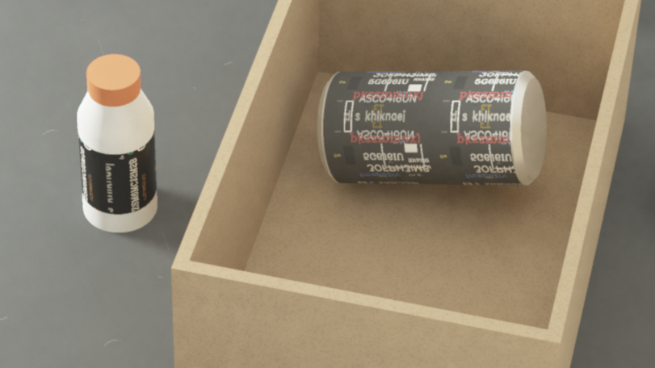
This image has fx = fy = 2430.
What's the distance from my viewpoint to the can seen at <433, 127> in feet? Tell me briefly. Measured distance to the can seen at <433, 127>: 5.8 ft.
That's given as 5.8 ft.

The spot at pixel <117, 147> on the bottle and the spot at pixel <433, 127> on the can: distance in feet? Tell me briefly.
I get 0.8 ft.

